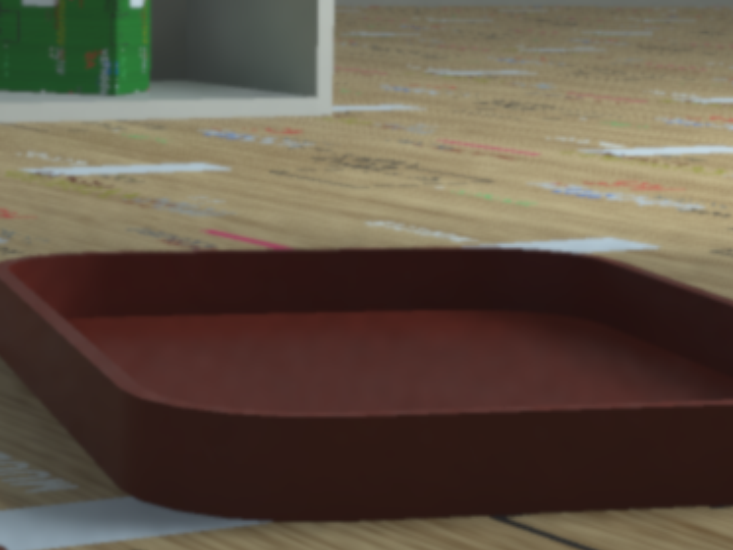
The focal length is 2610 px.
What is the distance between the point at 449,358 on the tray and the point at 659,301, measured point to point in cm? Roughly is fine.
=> 8
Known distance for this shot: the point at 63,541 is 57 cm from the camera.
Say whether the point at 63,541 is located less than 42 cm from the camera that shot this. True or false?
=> False.
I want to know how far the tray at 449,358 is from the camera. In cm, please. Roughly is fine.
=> 81
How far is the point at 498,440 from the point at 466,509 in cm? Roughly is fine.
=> 2
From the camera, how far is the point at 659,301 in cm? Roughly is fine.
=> 84
